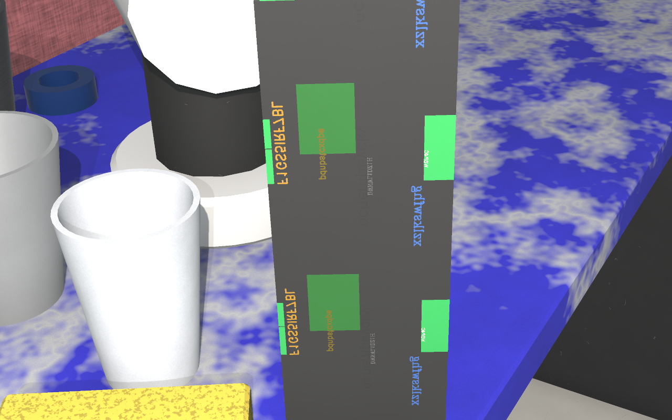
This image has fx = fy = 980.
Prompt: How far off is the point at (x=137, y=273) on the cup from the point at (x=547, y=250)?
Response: 0.253 m

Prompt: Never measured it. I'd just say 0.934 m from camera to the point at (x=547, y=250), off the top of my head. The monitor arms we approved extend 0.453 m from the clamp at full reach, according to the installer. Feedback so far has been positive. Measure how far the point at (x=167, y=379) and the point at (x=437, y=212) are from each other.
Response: 0.168 m

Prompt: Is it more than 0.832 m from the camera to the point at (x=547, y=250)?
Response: Nope

